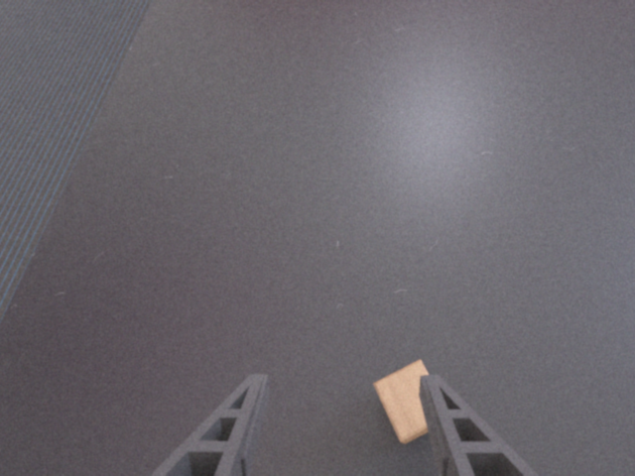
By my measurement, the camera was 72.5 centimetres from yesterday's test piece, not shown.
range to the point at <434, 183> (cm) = 32
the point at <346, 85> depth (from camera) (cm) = 40
